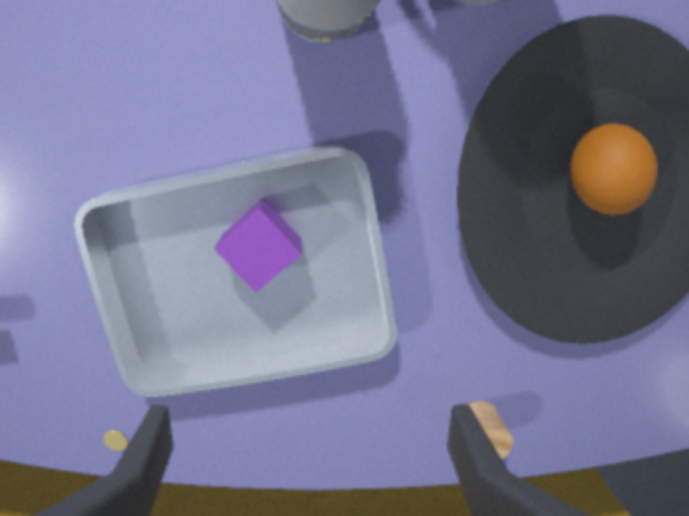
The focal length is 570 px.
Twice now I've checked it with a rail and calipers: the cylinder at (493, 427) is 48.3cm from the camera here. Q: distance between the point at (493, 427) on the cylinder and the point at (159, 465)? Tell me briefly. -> 39.1cm
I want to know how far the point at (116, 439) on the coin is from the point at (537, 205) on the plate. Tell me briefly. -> Straight line: 45.3cm.
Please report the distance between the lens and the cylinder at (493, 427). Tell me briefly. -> Based on your figure, 48.3cm.
